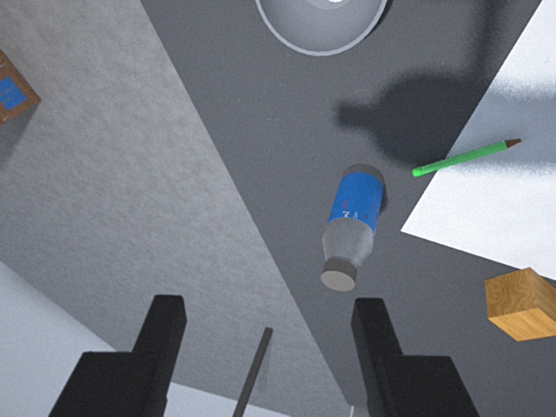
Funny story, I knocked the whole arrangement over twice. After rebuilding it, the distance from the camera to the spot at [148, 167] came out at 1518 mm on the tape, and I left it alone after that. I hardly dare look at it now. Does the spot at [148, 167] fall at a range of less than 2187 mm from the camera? yes
